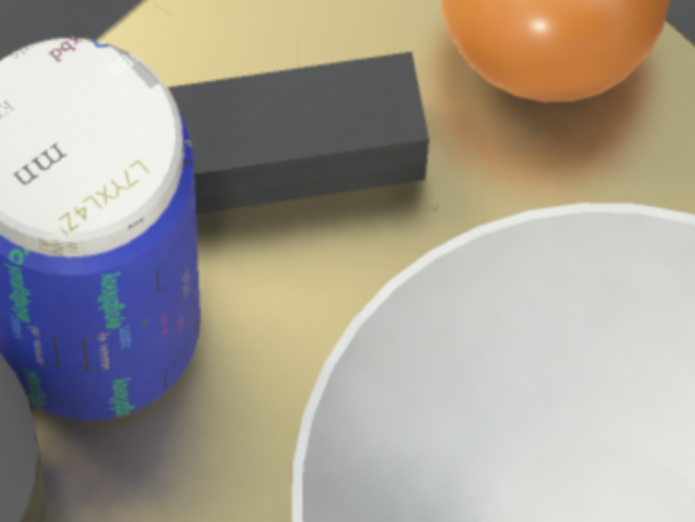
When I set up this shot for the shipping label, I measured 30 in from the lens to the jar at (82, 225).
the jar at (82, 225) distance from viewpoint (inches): 30
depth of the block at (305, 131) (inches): 34
